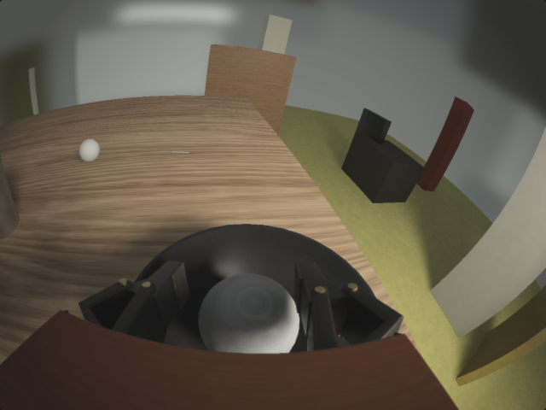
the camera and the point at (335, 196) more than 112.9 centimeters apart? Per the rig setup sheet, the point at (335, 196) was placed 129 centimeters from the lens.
yes
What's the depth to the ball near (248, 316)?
7.3 centimeters
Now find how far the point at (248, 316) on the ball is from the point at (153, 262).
5.6 centimeters
